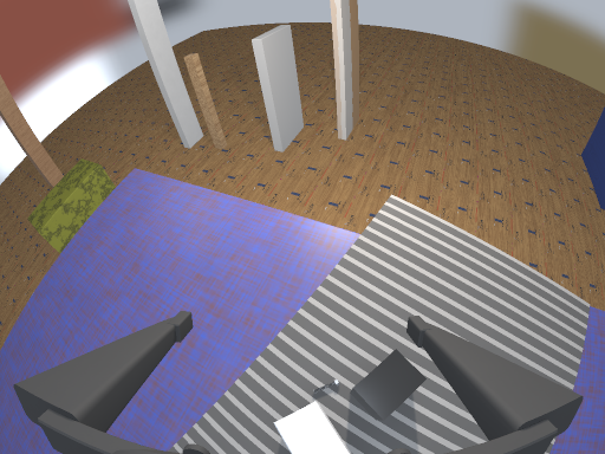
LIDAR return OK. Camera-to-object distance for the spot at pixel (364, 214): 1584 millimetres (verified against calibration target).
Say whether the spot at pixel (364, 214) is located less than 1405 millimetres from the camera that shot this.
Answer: No
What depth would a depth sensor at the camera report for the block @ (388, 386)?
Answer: Approximately 245 millimetres
